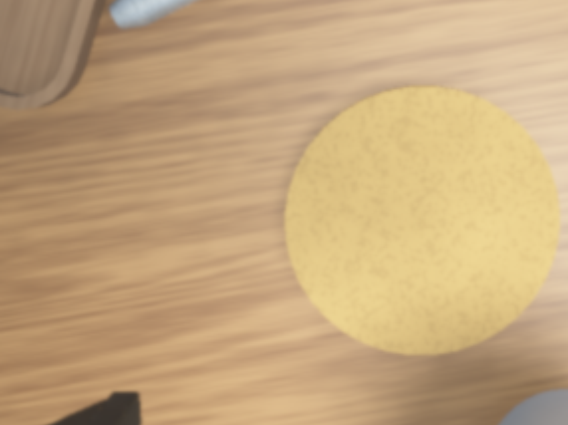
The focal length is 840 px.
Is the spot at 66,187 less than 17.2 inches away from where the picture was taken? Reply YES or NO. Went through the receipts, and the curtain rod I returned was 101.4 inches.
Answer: YES
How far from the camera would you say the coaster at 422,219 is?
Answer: The camera is separated from the coaster at 422,219 by 10.9 inches.
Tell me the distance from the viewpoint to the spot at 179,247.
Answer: The distance between the lens and the spot at 179,247 is 11.4 inches.
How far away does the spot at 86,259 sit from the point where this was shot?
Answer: The depth of the spot at 86,259 is 11.6 inches.
